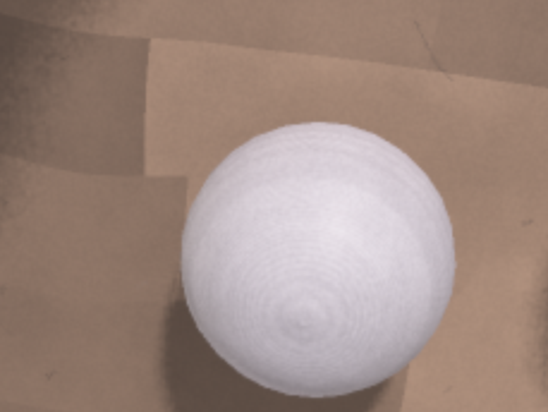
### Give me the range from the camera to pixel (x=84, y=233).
23.1 centimetres

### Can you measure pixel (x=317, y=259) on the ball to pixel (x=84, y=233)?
7.4 centimetres

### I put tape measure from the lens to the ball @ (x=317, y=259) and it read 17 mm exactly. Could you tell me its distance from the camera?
I think there's been a mix-up: it looks like 17.4 centimetres, not 17 mm.

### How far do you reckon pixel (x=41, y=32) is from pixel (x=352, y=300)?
8.8 centimetres

